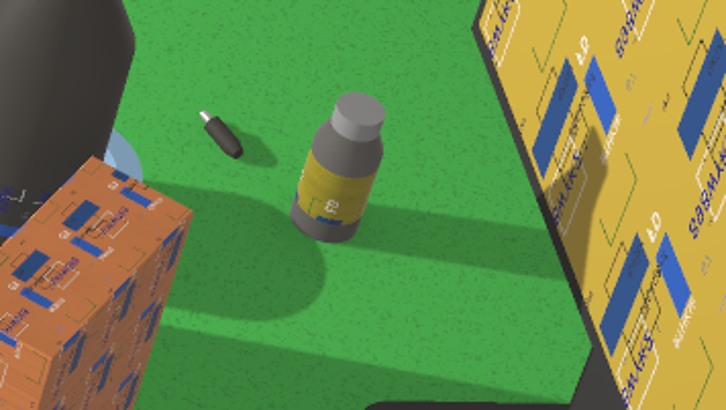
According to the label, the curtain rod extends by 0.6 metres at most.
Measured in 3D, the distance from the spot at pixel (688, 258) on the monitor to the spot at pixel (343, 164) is 0.4 metres.
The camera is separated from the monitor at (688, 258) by 2.4 metres.
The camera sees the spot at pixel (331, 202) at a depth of 2.7 metres.
